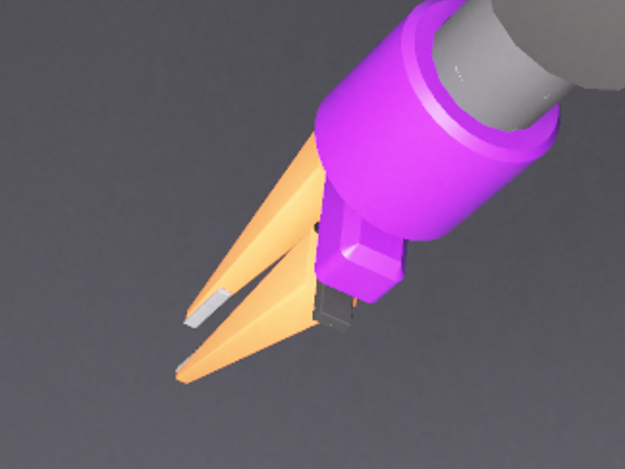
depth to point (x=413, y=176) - 0.674 m
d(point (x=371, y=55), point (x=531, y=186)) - 0.531 m
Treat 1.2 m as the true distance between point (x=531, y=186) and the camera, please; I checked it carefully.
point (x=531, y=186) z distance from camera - 1.2 m
